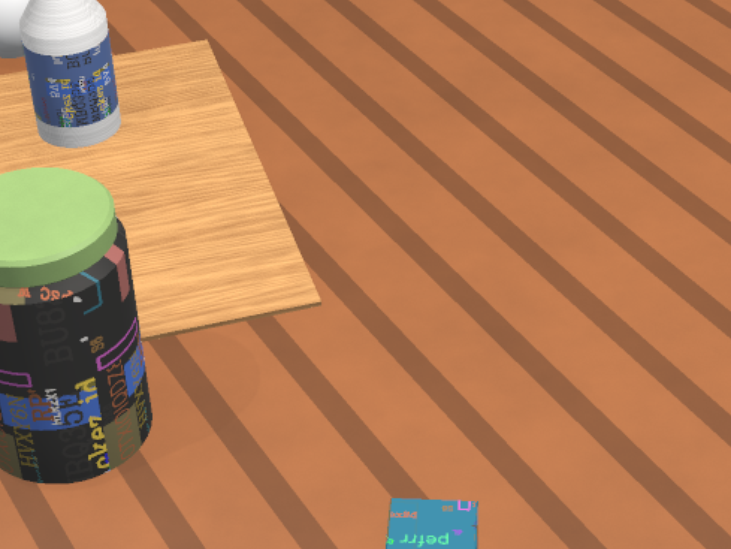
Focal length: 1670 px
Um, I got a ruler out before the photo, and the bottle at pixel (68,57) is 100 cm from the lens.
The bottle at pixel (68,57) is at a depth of 100 cm.
